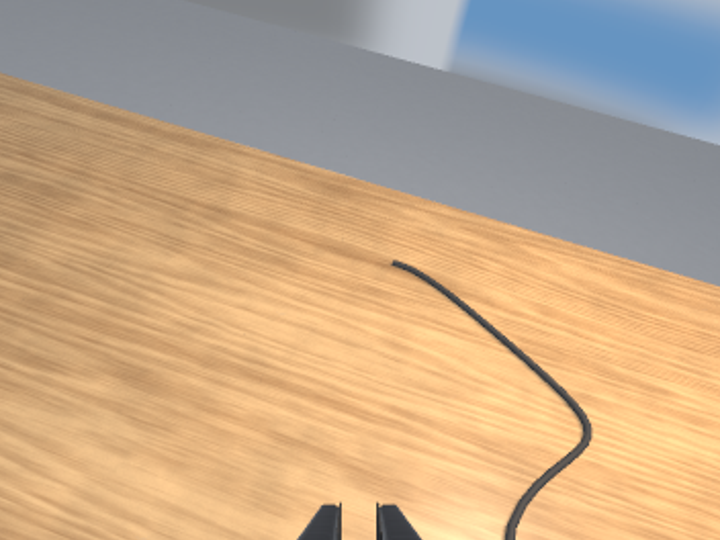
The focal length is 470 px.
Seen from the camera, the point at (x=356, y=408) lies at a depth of 36.7 cm.
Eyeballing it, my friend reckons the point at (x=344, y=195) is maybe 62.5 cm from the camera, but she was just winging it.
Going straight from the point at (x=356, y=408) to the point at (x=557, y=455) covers 16.7 cm.
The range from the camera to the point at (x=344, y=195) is 62.3 cm.
